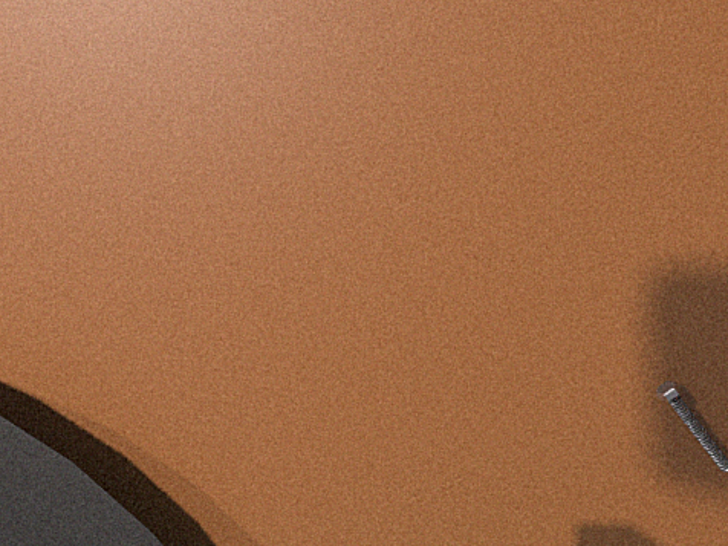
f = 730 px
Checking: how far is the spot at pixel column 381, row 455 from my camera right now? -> Depth: 173 millimeters.
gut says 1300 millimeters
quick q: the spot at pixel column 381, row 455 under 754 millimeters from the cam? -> yes
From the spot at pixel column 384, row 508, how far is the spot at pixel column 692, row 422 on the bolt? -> It's about 76 millimeters.
